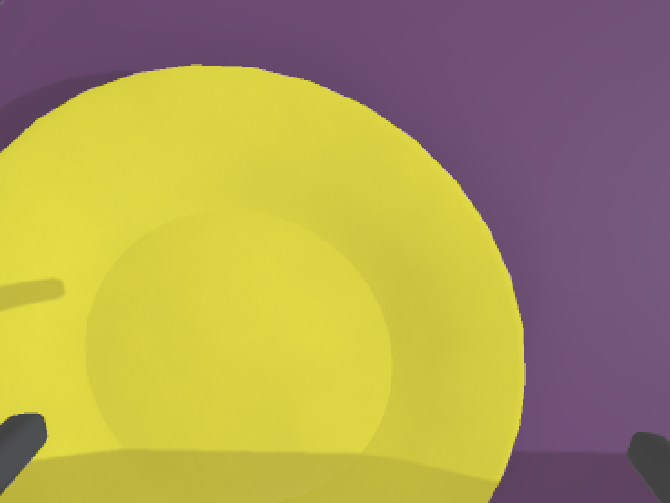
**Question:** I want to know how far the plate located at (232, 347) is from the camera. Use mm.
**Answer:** 216

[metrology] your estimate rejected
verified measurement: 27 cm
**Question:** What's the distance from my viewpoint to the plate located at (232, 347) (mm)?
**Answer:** 270

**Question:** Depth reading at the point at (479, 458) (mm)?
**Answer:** 246

